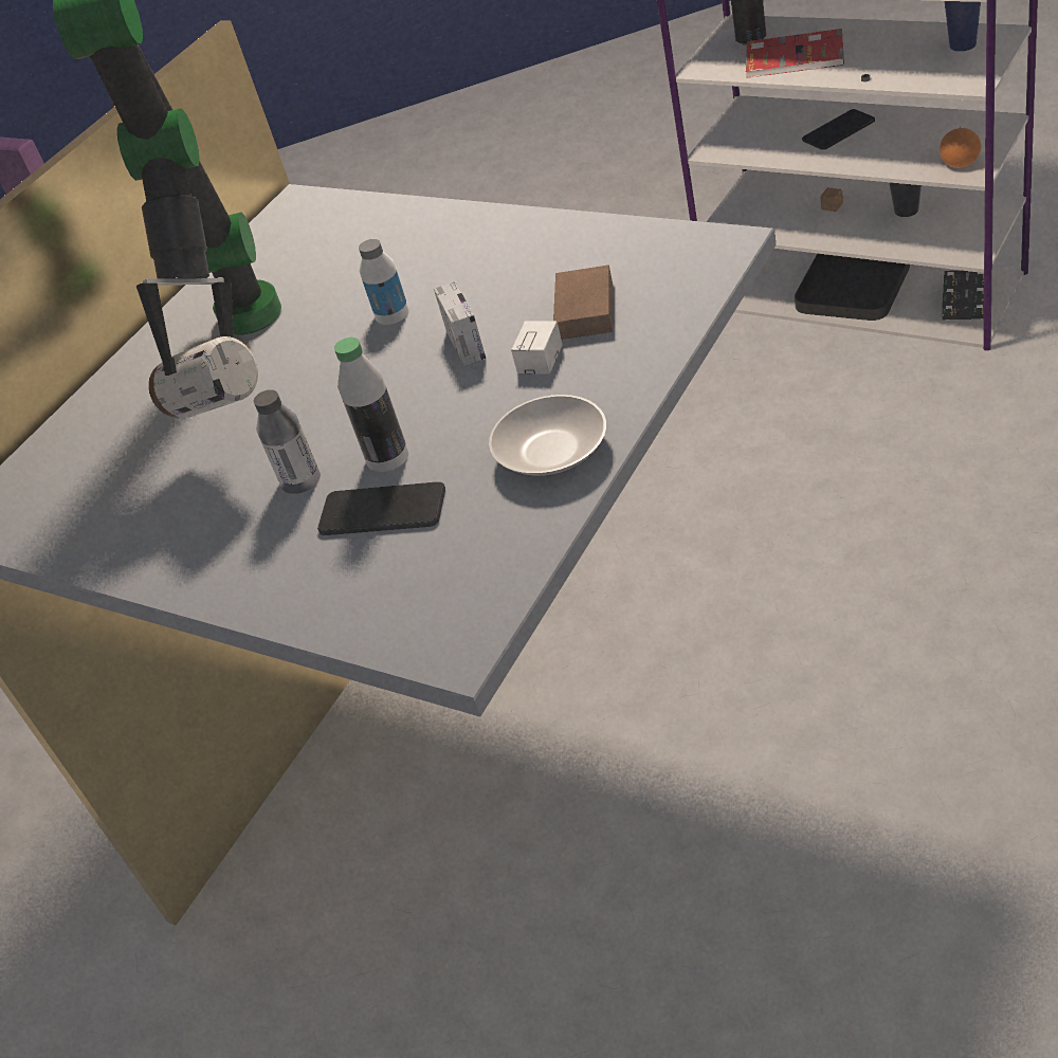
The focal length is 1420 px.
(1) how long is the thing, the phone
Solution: 0.15 meters
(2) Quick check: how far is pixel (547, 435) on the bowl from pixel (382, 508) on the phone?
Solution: 0.22 meters
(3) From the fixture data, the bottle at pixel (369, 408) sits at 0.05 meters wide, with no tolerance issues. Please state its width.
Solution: 0.05 meters
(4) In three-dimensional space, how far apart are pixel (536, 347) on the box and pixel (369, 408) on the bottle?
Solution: 0.24 meters
